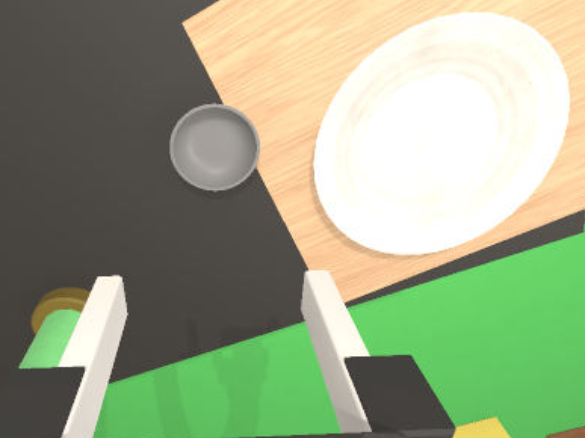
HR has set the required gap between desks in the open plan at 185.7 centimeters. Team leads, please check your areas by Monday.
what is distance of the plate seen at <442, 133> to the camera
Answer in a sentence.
It's roughly 39.1 centimeters from the lens.
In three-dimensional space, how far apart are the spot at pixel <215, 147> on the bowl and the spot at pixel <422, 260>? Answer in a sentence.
It's about 27.2 centimeters.
